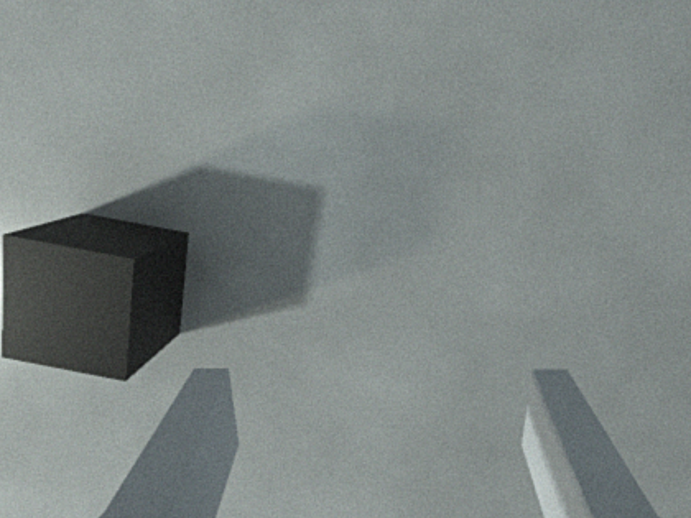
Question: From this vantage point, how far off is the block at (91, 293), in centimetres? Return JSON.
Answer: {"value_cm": 17.1}

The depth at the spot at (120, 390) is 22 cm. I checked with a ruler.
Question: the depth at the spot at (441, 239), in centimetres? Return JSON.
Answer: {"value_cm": 18.9}

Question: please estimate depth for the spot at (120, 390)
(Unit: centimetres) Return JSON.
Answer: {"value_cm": 22}

